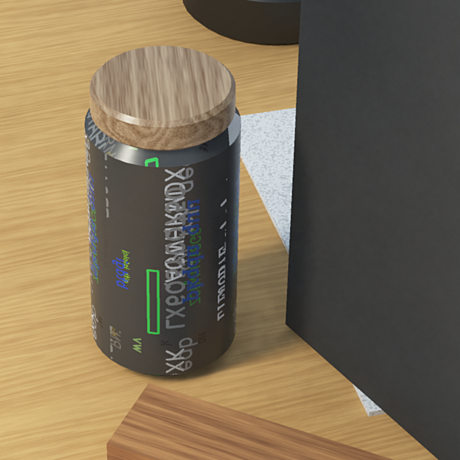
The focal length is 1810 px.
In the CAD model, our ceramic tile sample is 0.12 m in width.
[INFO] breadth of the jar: 0.07 m
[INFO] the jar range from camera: 0.76 m
